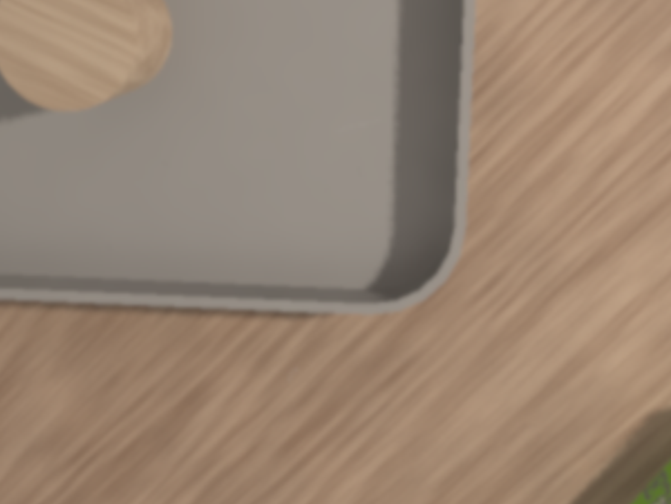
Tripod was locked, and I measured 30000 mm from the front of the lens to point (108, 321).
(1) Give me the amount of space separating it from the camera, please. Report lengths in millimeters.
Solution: 30000 mm can't be right. It looks like about 381 mm.
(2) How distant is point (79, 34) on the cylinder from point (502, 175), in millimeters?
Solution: 126 mm.
